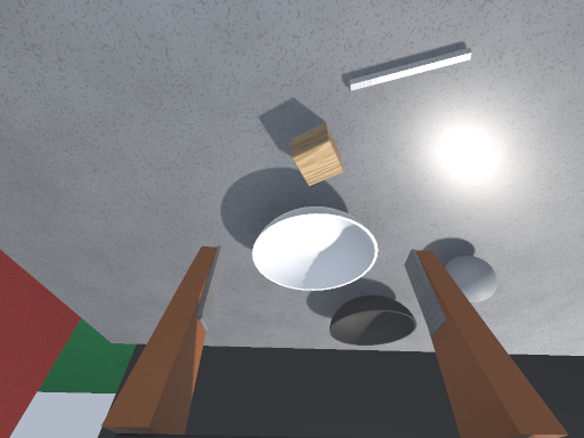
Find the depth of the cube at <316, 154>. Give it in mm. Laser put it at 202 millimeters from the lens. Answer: 202 millimeters
